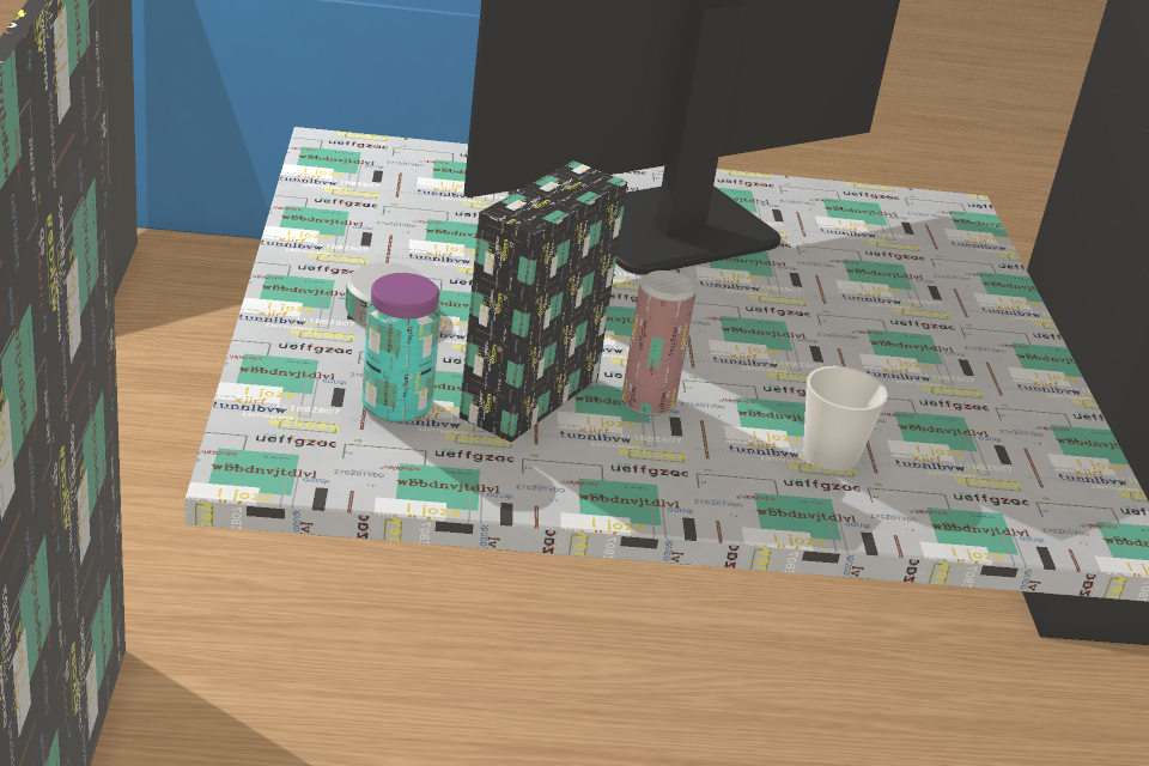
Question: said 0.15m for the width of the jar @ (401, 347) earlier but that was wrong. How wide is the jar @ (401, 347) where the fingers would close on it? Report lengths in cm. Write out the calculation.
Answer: Distance: about 149.7 cm
Edge pixels: (365, 344), (437, 350)
Span in the image = sqrt((437 - 365)^2 + (350 - 344)^2) = 72 px
Focal length: about 1660 px
Real span = distance * span in the image / focal length = 149.7 * 72 / 1660 = 6.5 cm
